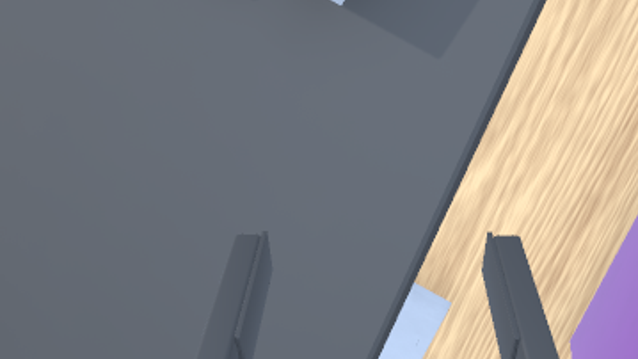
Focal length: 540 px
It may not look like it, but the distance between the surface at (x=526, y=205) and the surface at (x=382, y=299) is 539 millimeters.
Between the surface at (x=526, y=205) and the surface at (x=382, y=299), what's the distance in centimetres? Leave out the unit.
53.9
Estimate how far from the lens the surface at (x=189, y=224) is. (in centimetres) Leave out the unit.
22
